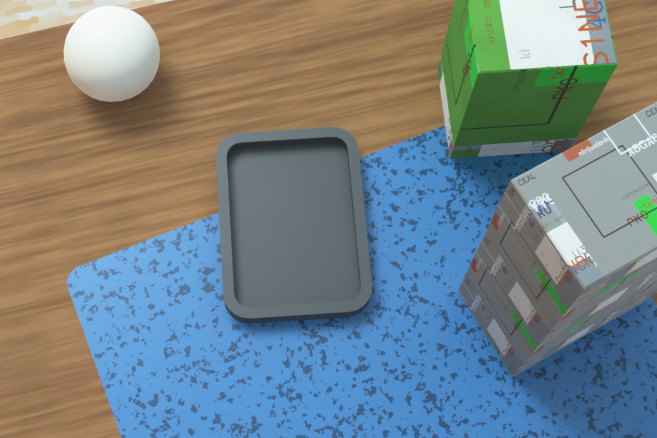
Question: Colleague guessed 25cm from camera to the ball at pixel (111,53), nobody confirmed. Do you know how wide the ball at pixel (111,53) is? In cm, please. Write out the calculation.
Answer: Distance from the camera ≈ 69.1 cm
Endpoints: (64, 54), (159, 54)
Size in the image = 159 - 64 = 95 px
Focal length ≈ 1180 px
Physical size = distance from the camera · size in the image / focal length = 69.1 · 95 / 1180 = 5.6 cm
